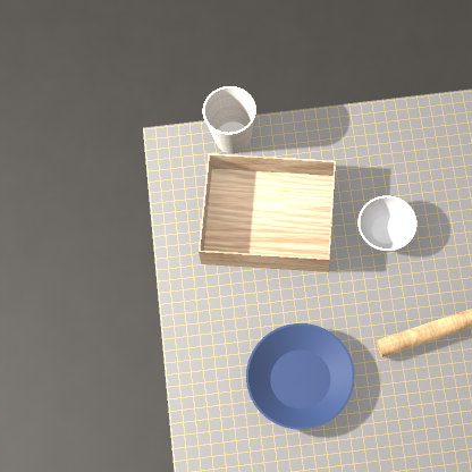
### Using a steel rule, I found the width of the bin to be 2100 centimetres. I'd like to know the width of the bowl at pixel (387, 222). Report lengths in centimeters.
8 centimetres

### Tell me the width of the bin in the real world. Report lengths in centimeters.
Roughly 18 centimetres. The 2100 centimetres figure must have the wrong number or unit.

